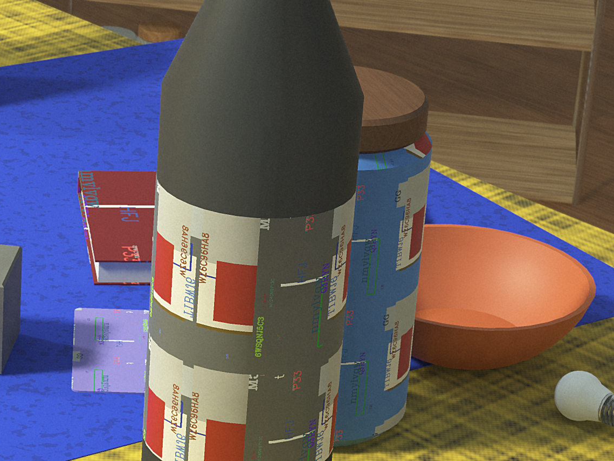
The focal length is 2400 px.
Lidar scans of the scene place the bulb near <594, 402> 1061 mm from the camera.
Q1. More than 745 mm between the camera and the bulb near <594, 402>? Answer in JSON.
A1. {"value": true}

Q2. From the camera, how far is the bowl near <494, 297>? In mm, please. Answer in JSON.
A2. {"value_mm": 1168}

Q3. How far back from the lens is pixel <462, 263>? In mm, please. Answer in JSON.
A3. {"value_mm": 1176}

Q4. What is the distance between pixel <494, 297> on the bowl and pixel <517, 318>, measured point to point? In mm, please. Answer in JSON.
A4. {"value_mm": 19}

